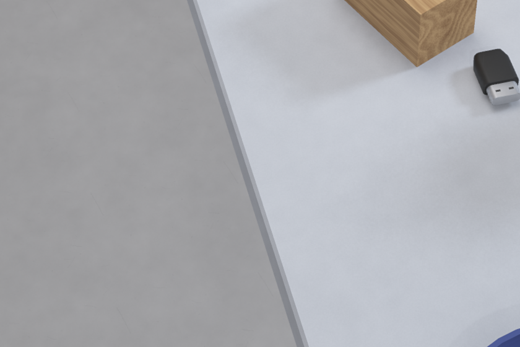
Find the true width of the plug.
2.2 cm
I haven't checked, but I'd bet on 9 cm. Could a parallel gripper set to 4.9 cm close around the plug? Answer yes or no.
yes
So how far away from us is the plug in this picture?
83.2 cm
